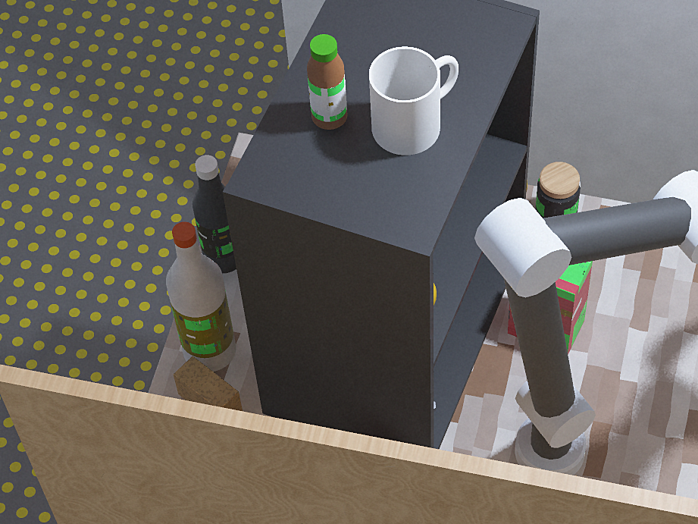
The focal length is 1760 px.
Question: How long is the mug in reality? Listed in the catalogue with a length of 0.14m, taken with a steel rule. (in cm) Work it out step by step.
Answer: Real span = 14.0 cm, as given
No estimate is needed, so the answer is 14.0 cm.
